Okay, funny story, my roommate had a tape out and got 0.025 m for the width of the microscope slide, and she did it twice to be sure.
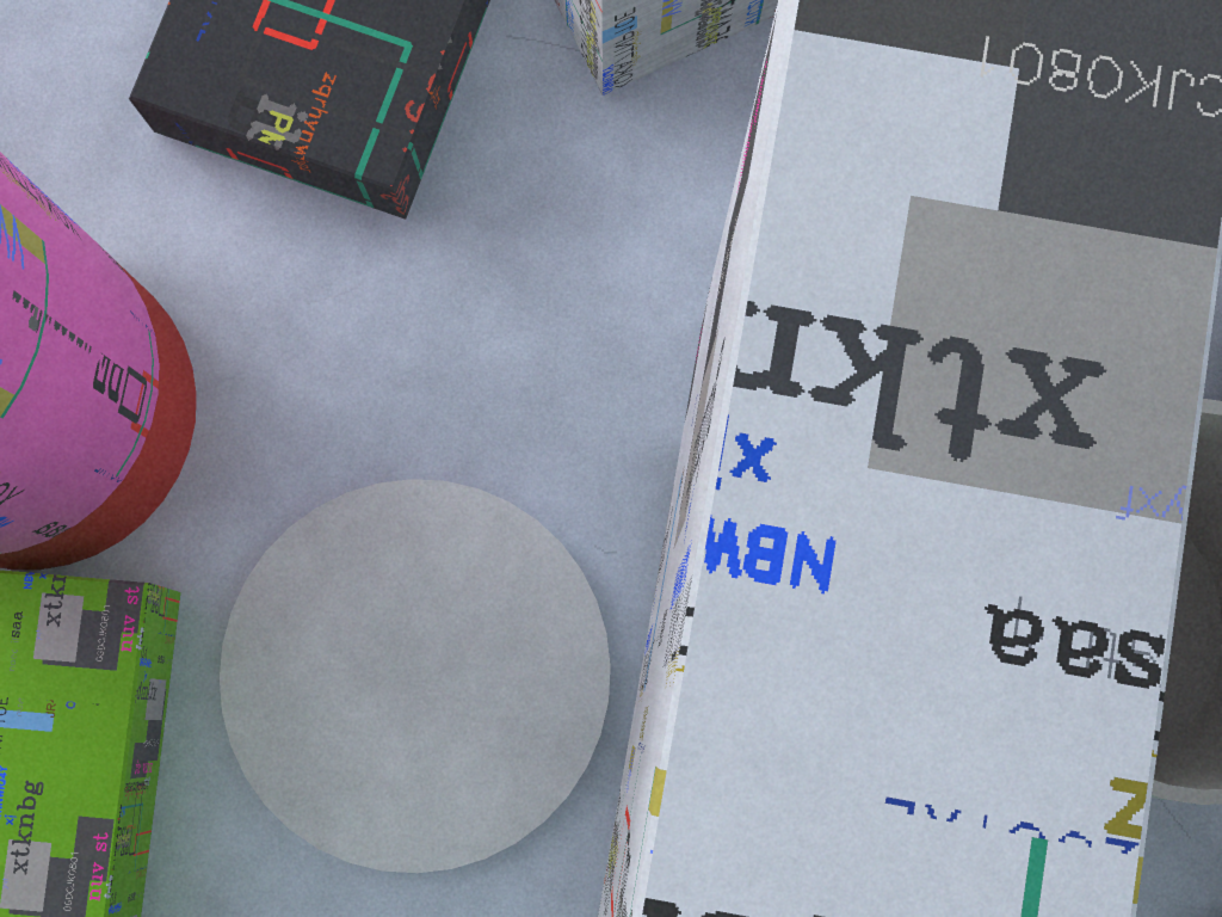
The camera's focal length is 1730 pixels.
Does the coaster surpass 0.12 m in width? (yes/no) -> no
